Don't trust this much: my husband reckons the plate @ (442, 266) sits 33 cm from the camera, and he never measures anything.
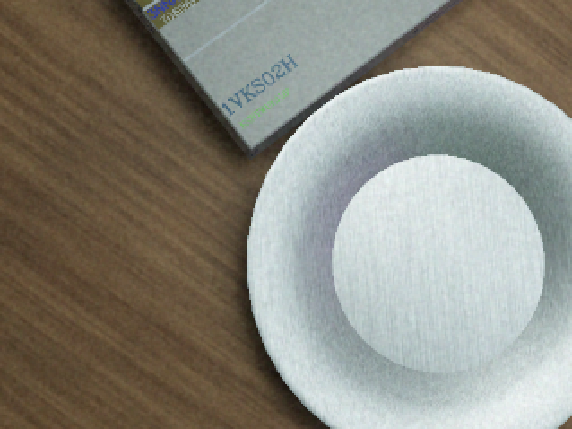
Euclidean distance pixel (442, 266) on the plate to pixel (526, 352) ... 6 cm
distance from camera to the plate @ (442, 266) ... 39 cm
